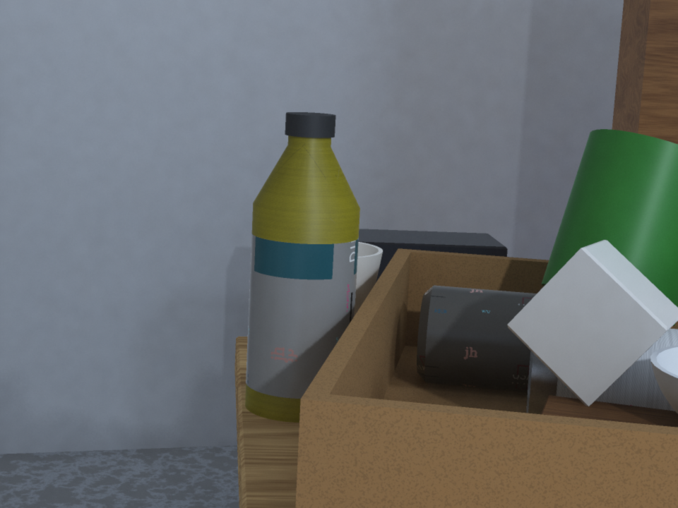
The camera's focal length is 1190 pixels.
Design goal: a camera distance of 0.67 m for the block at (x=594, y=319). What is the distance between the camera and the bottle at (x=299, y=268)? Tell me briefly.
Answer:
I'd estimate 0.698 m.
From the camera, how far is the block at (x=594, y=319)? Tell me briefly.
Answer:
0.619 m.
